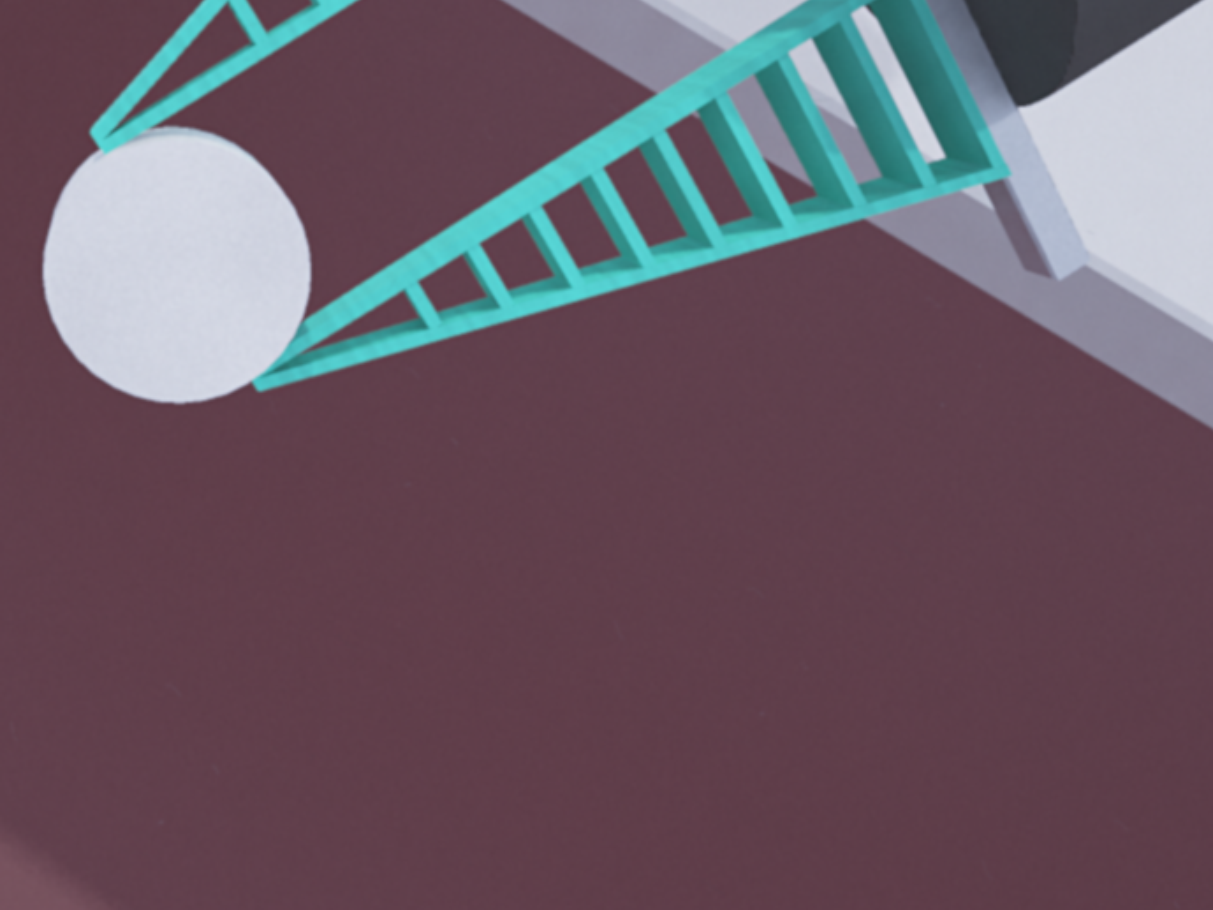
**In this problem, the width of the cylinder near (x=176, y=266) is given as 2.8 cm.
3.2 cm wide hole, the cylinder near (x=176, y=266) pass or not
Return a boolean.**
True

